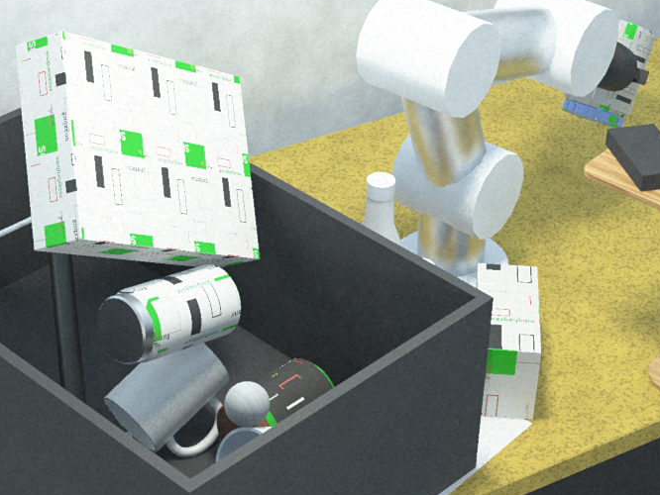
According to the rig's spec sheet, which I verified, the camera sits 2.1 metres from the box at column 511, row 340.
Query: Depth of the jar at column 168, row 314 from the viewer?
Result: That's 1.93 metres.
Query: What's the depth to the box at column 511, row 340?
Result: 2.1 metres, going by the figure you gave.
